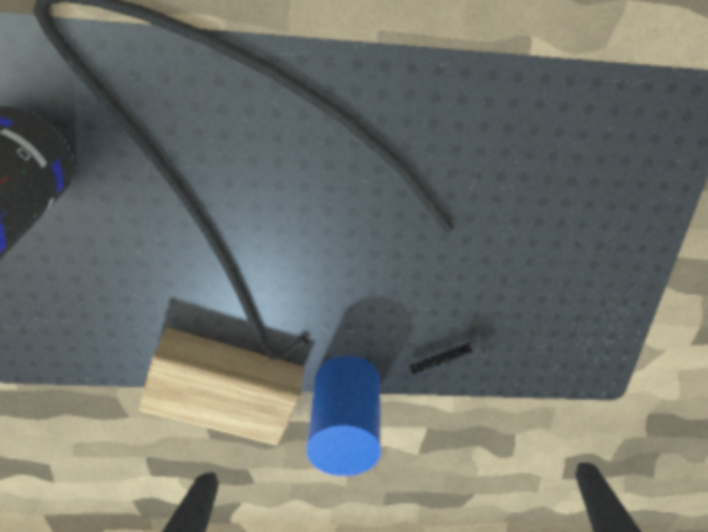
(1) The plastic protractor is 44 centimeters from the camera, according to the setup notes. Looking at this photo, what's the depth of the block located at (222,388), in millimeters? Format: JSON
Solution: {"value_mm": 404}
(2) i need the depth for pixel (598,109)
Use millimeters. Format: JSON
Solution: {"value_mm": 332}
